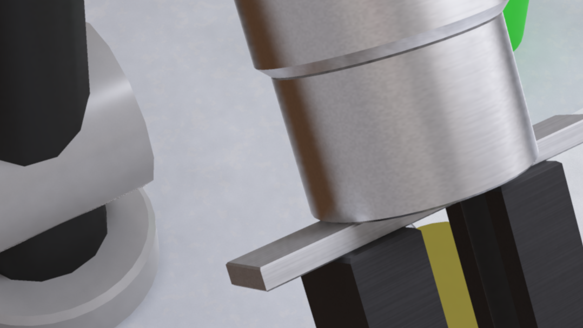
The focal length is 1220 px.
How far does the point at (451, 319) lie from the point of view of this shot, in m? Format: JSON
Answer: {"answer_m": 0.745}
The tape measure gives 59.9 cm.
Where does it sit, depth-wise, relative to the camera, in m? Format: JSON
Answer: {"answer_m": 0.599}
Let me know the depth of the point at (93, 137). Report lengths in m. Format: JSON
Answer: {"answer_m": 0.535}
